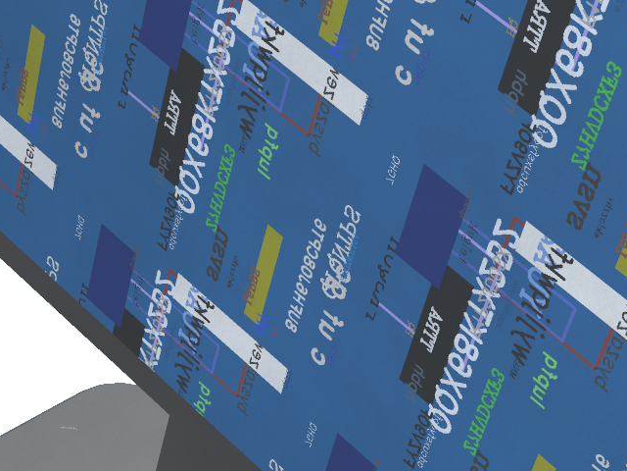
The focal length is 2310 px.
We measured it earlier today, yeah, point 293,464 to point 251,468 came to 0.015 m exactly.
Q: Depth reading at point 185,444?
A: 0.517 m
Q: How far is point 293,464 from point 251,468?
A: 0.015 m
